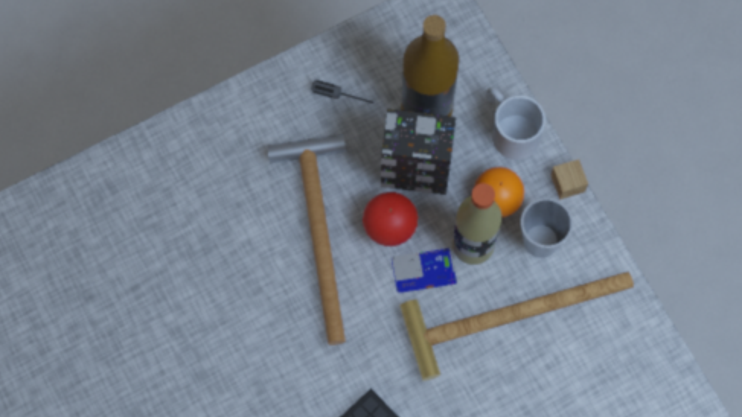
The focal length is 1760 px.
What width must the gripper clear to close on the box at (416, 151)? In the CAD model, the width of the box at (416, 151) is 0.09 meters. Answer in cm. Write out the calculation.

Actual size = 9.0 cm (from the question)
So the width is 9.0 cm.
